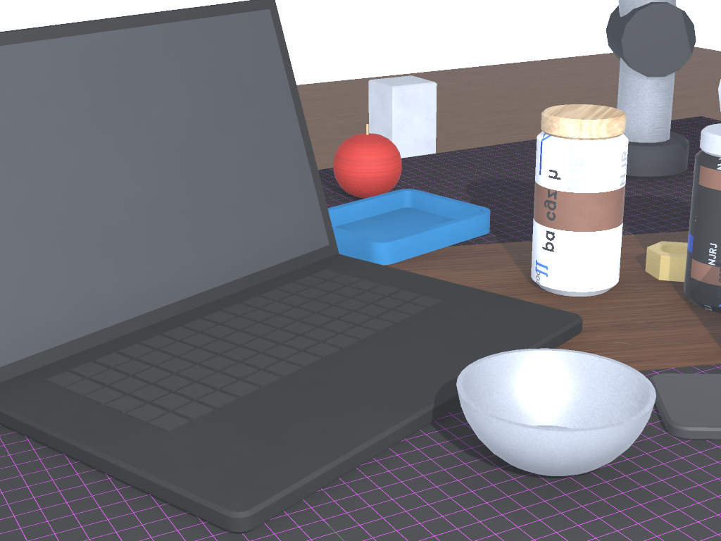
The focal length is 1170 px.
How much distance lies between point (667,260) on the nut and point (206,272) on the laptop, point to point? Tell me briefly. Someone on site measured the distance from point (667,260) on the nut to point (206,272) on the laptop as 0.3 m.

Between point (667,260) on the nut and point (206,272) on the laptop, the distance is 0.3 m.

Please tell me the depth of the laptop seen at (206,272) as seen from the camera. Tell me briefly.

The depth of the laptop seen at (206,272) is 0.712 m.

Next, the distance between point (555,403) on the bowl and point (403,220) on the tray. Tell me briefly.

Going straight from point (555,403) on the bowl to point (403,220) on the tray covers 0.35 m.

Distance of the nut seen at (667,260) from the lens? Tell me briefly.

Measured from the camera, the nut seen at (667,260) is 0.769 m away.

